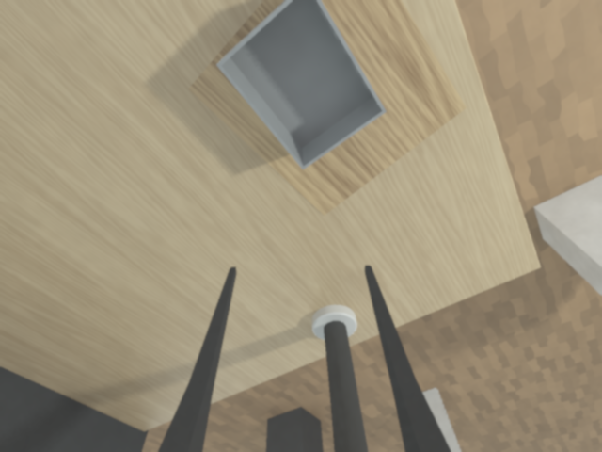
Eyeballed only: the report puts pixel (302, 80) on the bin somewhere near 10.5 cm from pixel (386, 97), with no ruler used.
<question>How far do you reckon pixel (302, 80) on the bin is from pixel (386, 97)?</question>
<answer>Roughly 11 cm</answer>
